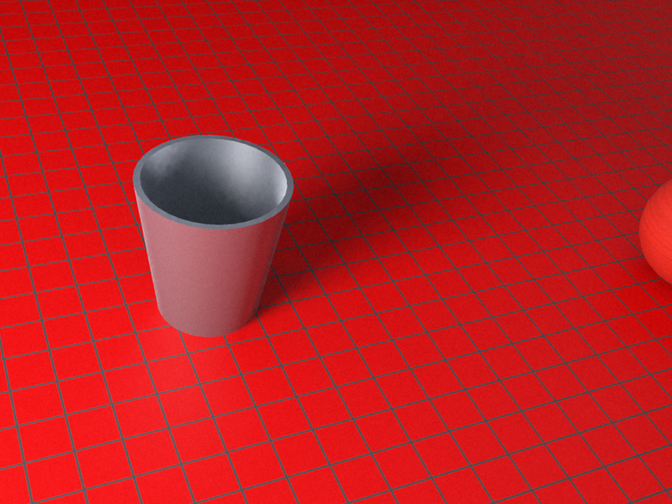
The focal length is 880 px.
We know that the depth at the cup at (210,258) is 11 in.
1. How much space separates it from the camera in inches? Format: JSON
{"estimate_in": 11}
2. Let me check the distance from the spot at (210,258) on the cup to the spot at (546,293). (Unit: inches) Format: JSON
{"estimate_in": 5.7}
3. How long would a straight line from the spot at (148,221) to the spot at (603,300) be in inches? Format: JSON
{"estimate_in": 7.3}
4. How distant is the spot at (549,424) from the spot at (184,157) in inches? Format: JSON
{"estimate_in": 6.1}
